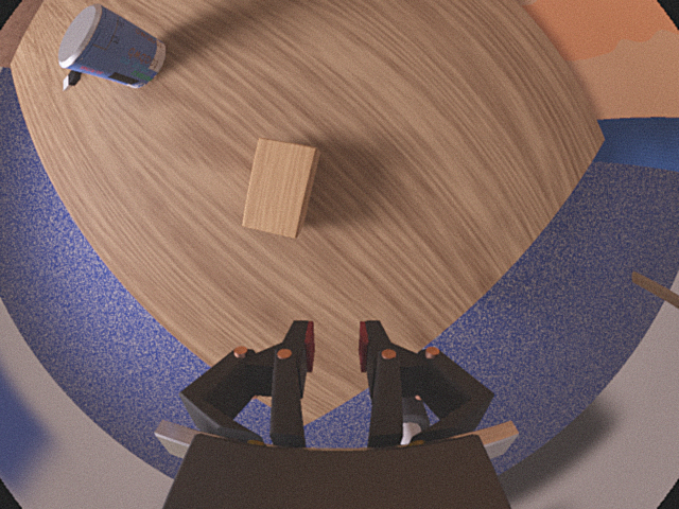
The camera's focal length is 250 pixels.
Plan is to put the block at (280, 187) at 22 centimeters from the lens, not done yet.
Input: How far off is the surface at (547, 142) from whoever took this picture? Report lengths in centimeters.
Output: 21.6 centimeters
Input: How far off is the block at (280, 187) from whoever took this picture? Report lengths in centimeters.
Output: 19.2 centimeters
